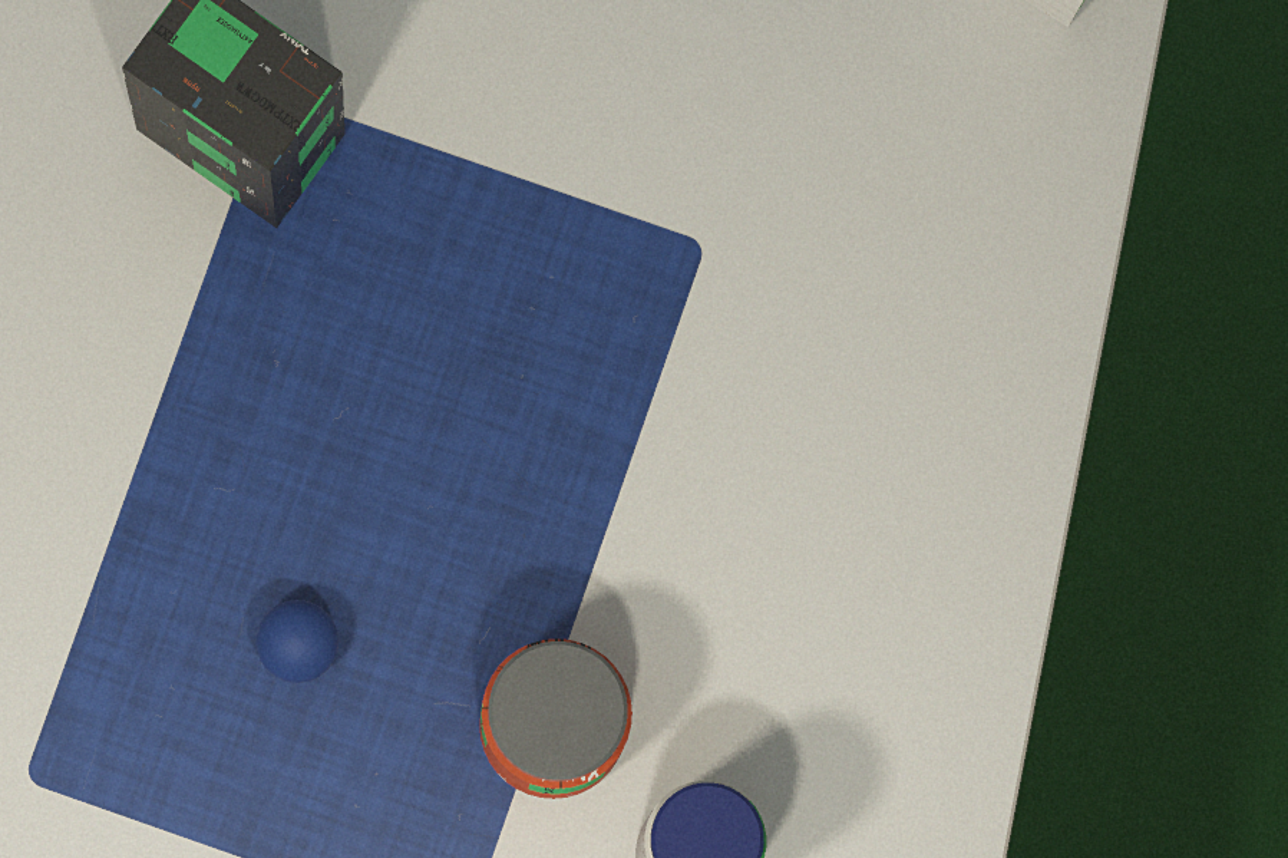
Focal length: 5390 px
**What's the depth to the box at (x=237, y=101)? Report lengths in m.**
2.67 m.

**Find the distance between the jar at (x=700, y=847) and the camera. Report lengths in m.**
2.66 m.

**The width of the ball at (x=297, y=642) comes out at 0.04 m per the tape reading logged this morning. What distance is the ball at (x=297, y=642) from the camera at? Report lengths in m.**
2.63 m.

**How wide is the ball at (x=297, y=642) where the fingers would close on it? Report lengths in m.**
0.04 m.

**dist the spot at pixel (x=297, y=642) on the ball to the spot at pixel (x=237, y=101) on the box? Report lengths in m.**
0.27 m.

